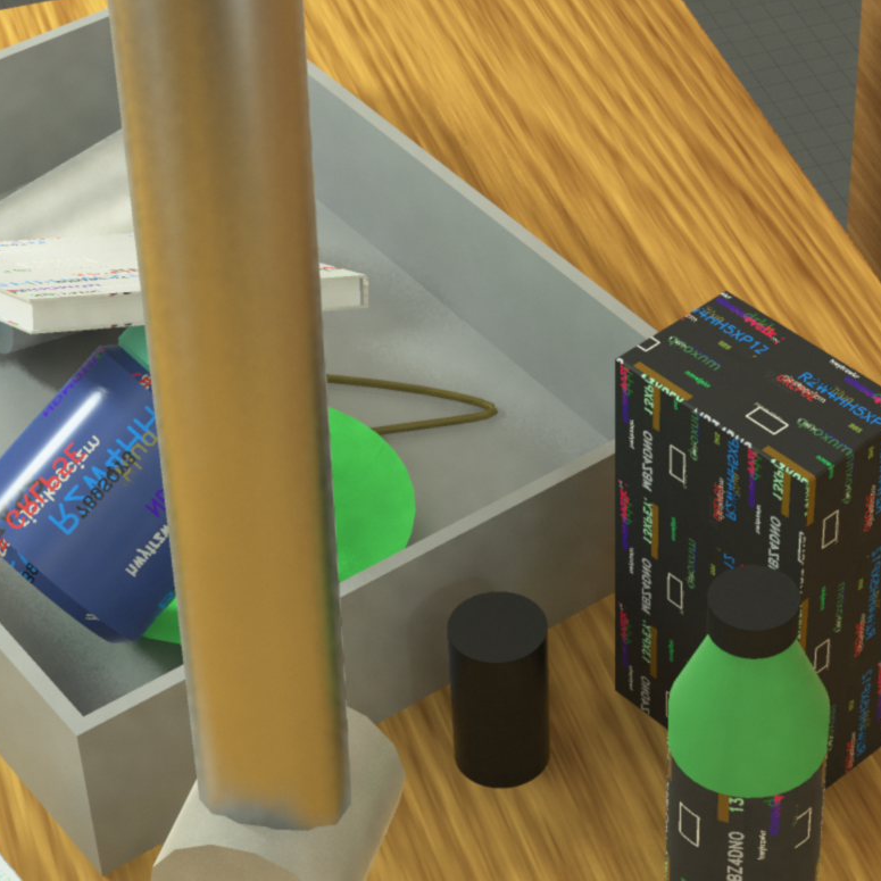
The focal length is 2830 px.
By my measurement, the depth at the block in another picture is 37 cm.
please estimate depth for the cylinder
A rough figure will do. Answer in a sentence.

It's roughly 103 cm from the lens.

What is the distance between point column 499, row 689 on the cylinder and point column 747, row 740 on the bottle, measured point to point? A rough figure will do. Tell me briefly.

About 14 cm apart.

